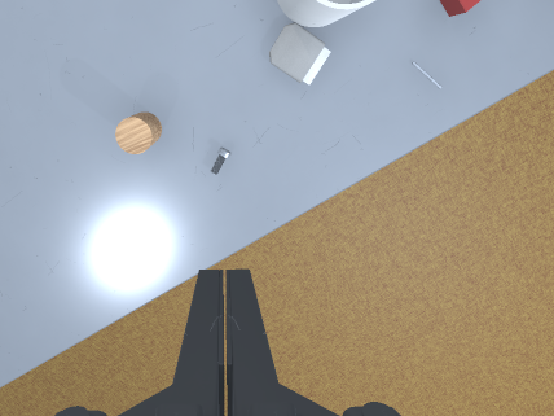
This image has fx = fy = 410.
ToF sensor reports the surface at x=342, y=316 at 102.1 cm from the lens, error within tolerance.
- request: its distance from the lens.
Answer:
102.1 cm
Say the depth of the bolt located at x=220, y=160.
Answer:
29.8 cm
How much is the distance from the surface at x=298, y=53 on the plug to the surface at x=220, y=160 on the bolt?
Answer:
8.8 cm
